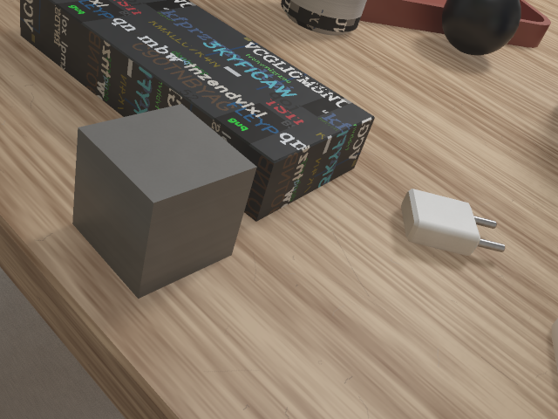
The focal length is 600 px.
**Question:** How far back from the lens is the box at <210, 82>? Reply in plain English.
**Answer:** The box at <210, 82> is at a depth of 30.3 centimeters.

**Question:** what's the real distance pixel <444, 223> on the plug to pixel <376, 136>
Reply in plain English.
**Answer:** Measured in 3D, the distance from pixel <444, 223> on the plug to pixel <376, 136> is 10 centimeters.

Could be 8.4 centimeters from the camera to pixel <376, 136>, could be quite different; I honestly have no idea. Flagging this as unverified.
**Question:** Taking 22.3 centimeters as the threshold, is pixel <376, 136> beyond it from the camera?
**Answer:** yes

